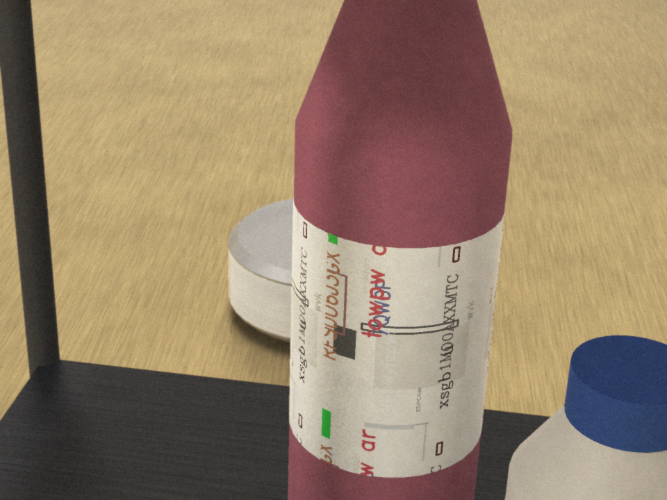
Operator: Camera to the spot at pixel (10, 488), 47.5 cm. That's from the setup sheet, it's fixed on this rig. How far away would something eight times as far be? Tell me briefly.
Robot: Going by the figure you gave, it's 380 cm.
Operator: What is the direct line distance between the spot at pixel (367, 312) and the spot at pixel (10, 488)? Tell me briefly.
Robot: Straight line: 17.7 cm.
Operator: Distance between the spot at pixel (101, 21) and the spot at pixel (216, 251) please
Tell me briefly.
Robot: I get 44.9 cm.
